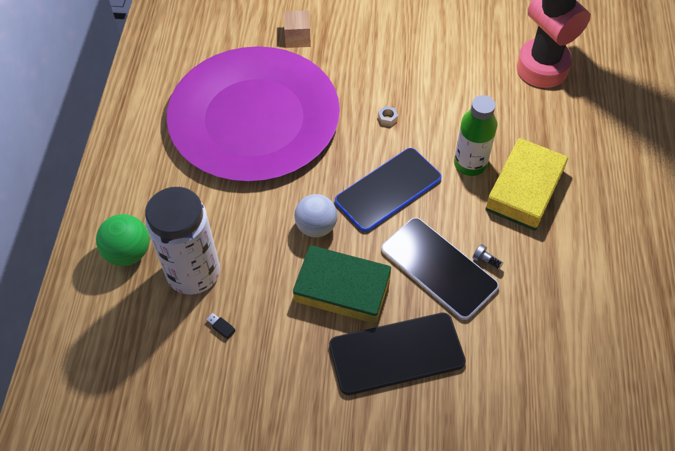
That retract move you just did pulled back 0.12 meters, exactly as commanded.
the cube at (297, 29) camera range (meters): 1.24
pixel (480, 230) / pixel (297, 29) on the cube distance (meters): 0.421
